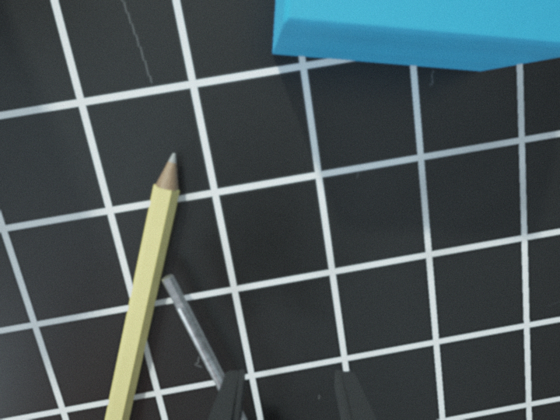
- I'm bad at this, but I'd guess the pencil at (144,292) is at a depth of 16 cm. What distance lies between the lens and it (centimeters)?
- 12.9 centimeters
